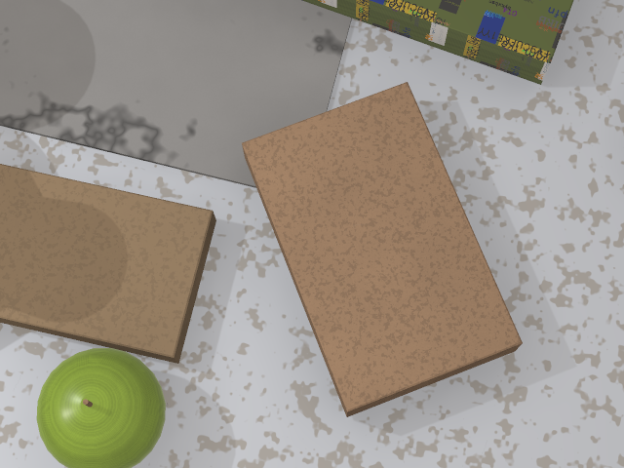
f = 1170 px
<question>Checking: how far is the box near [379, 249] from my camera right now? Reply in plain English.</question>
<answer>Approximately 23.2 in.</answer>
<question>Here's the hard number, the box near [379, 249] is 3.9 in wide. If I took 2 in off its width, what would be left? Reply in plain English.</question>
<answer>That would be 1.9 in.</answer>
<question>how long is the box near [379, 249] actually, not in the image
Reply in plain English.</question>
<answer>6.3 in.</answer>
